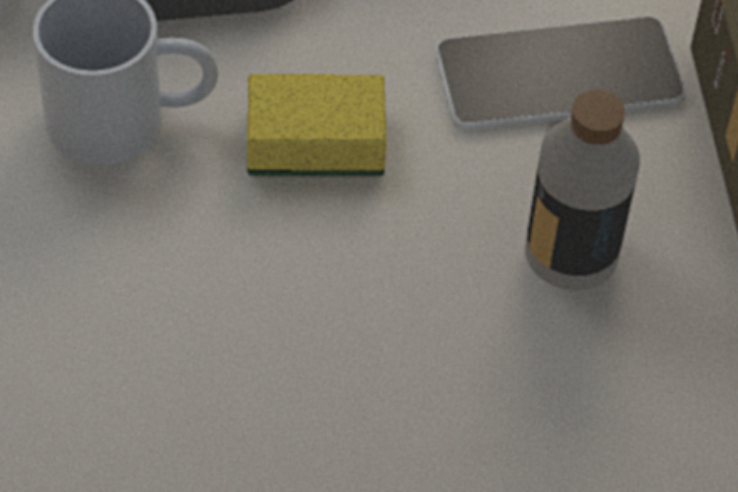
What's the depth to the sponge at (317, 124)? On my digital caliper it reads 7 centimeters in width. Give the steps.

True size ≈ 7.0 cm, as given
Endpoints: (248, 125), (385, 125)
Size in the image = 385 - 248 = 137 px
Focal length ≈ 2130 px
Distance from the camera = focal length · true size / size in the image = 2130 · 7.0 / 137 = 108.8 cm
